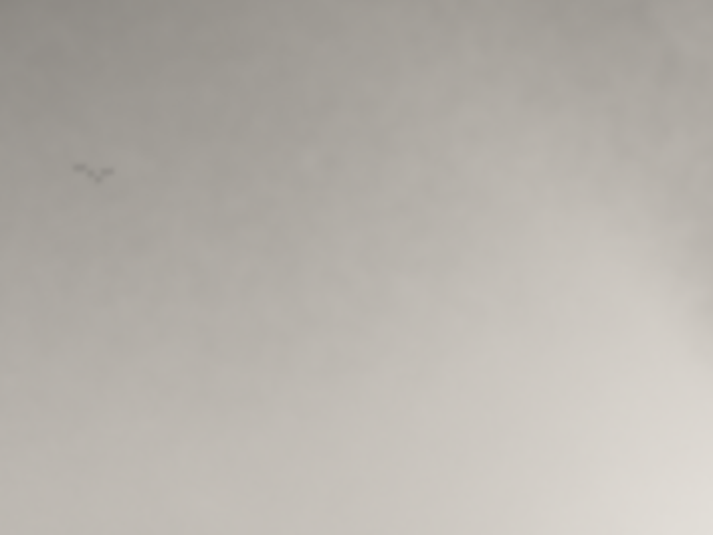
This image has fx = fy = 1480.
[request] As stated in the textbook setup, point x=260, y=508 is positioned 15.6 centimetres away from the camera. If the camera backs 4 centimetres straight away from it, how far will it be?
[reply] Going by the figure you gave, it's 19.6 centimetres.
